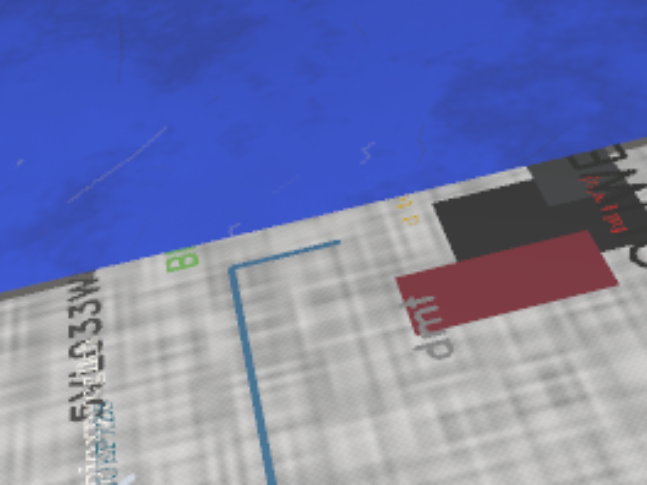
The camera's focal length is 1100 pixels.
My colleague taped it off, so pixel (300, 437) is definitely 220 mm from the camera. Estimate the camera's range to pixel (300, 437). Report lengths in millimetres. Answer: 220 mm
